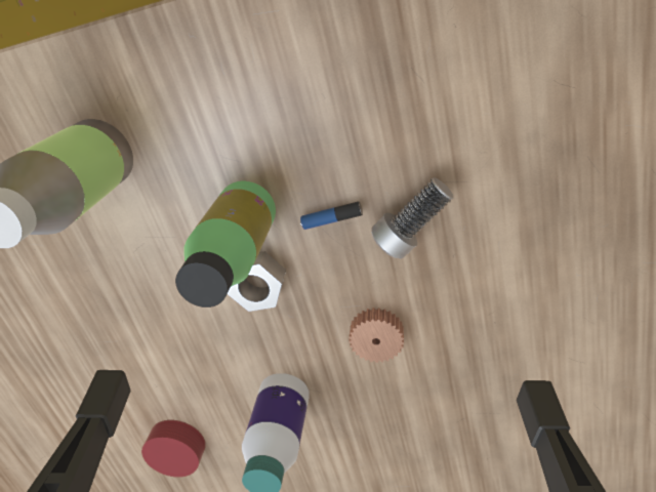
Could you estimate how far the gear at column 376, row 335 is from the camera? Roughly 40.4 centimetres.
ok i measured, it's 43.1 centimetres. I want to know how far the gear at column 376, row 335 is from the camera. 43.1 centimetres, going by the figure you gave.
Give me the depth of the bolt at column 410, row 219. 36.7 centimetres.
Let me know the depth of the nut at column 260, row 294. It's 43.1 centimetres away.
